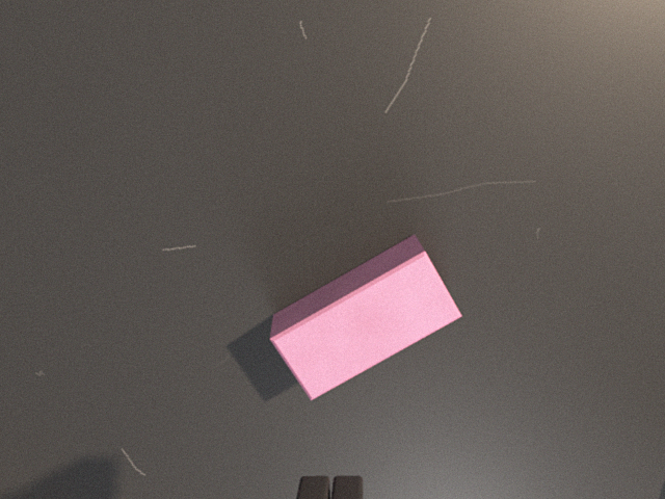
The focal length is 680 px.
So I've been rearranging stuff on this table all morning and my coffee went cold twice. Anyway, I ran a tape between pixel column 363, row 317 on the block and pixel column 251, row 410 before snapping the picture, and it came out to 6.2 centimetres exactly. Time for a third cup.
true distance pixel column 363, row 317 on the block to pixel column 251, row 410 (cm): 6.2
